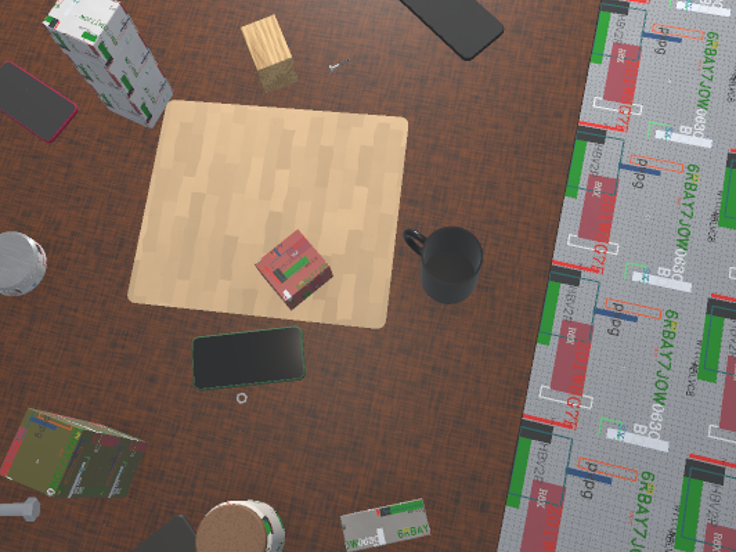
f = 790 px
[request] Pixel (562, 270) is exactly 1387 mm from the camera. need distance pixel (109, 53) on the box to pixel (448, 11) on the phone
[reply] 369 mm
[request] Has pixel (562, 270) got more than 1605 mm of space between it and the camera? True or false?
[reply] false
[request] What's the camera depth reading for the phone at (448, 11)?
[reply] 875 mm
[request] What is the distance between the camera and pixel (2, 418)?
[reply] 788 mm
